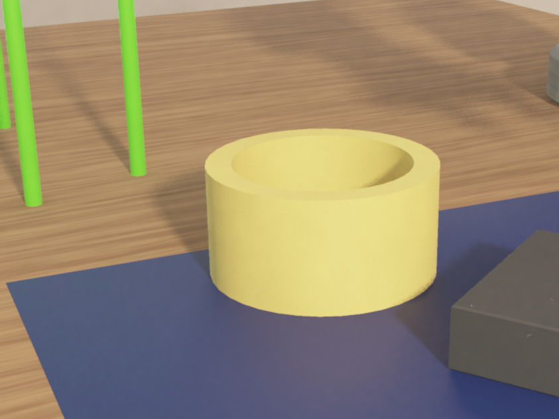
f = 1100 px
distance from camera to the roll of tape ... 41.6 centimetres
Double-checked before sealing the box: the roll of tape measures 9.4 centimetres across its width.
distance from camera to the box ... 37.3 centimetres
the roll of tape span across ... 9.4 centimetres
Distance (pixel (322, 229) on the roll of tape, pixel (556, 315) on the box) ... 9.6 centimetres
